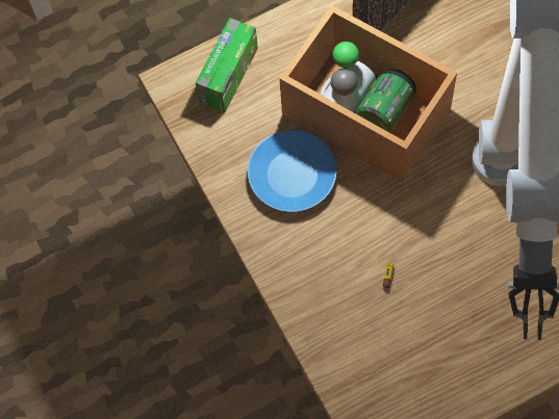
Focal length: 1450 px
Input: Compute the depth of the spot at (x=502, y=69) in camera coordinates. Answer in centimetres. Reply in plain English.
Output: 313 cm, roughly.
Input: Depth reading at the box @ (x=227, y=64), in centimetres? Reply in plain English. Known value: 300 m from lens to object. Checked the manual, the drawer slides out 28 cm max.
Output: 300 m can't be right. It looks like about 305 cm.
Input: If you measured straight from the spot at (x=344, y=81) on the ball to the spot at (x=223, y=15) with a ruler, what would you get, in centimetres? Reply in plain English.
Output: Straight line: 134 cm.
